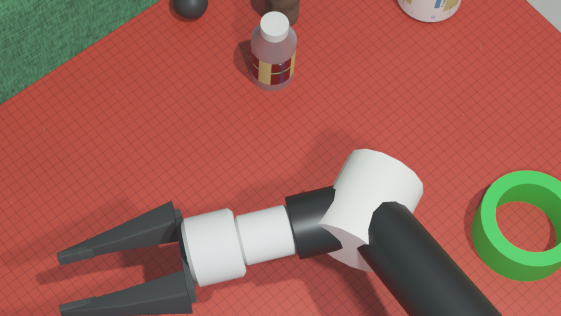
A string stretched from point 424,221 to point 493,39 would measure 24.7 centimetres.
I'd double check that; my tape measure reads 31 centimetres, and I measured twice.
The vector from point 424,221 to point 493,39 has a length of 31 centimetres.
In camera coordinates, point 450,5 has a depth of 153.7 centimetres.
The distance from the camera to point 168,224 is 125.4 centimetres.
